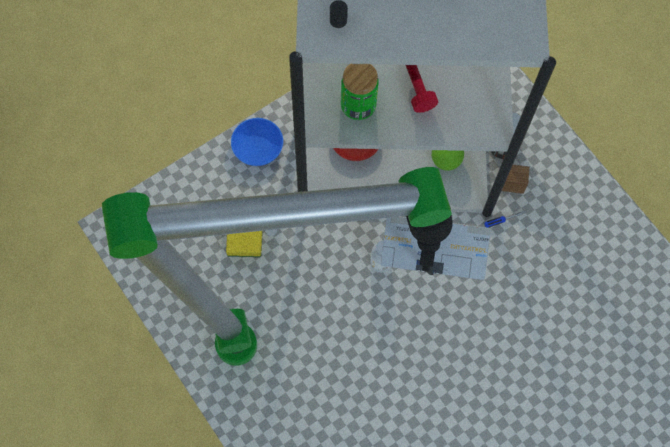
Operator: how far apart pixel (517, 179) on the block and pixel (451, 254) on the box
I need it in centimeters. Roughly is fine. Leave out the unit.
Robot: 47
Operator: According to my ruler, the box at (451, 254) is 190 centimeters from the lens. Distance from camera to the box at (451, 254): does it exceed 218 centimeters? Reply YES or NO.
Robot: NO
